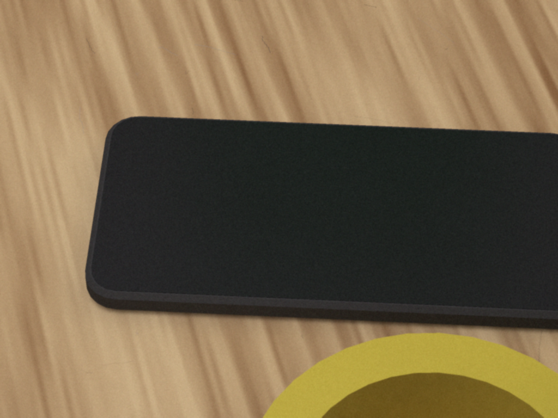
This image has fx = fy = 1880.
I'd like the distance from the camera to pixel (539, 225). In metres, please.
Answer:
0.566 m
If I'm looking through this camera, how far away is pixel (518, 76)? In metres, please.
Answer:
0.616 m
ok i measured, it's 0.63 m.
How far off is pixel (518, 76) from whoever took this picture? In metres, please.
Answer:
0.63 m
